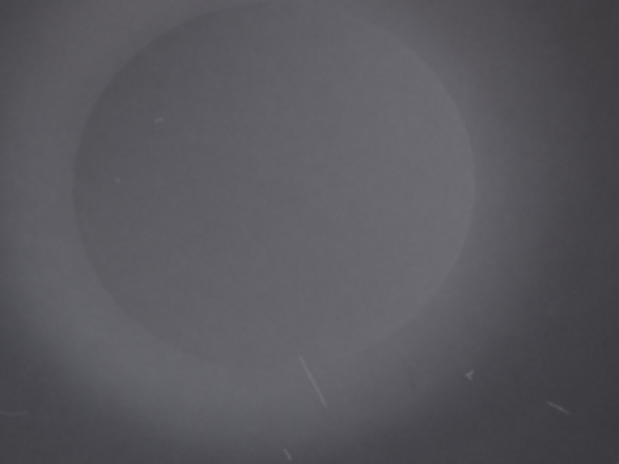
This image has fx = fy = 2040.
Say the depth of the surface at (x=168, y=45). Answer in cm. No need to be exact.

33 cm

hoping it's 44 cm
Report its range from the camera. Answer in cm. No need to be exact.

33 cm

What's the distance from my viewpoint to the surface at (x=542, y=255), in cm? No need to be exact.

31 cm

